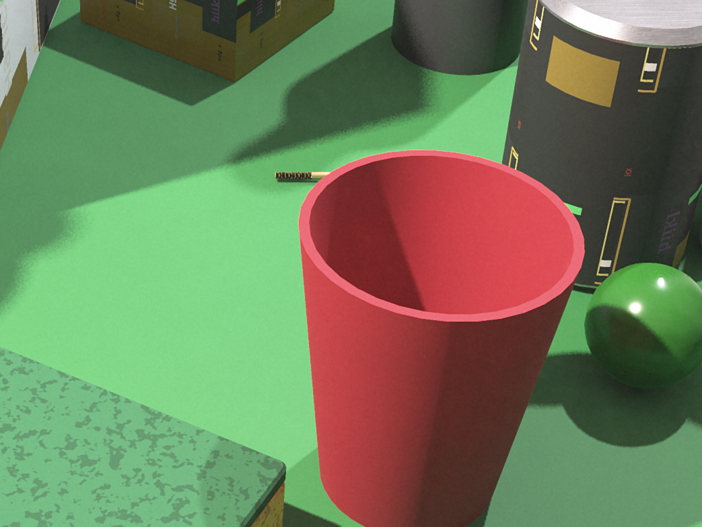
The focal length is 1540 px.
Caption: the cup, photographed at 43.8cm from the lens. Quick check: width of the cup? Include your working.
Distance ≈ 43.8 cm (given)
Edge pixels: (310, 353), (555, 332)
Size in the image = √((555 - 310)² + (353 - 332)²) = 246 px
Physical size = distance · size in the image / focal length = 43.8 · 246 / 1540 = 7.0 cm
